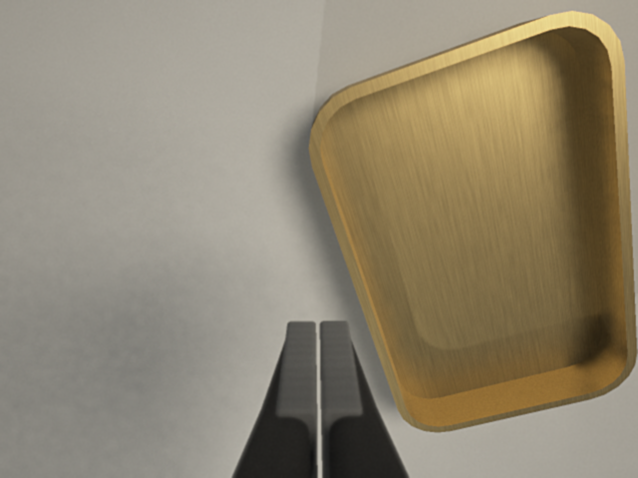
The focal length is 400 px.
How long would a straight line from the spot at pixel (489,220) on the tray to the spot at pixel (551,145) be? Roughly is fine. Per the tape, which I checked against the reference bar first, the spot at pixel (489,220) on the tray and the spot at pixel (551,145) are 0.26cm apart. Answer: About 4cm, going by the photo. Is 0.26cm a typo?
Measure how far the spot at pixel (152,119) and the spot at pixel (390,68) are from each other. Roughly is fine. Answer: 10cm
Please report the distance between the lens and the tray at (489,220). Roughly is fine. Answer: 17cm
